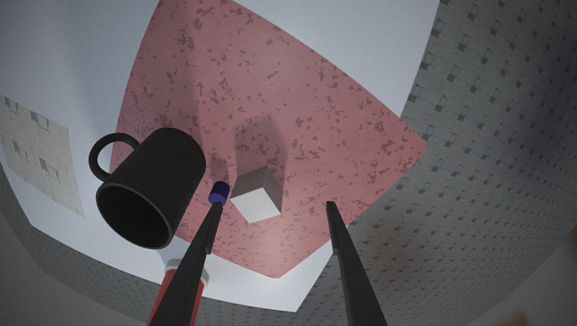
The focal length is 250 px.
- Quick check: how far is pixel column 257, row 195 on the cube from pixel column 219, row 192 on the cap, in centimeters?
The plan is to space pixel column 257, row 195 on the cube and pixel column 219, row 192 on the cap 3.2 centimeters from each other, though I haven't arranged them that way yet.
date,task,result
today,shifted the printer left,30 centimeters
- about 5.4 centimeters
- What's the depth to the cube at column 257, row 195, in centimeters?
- about 24.7 centimeters
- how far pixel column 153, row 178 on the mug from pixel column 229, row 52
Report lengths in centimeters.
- about 13.3 centimeters
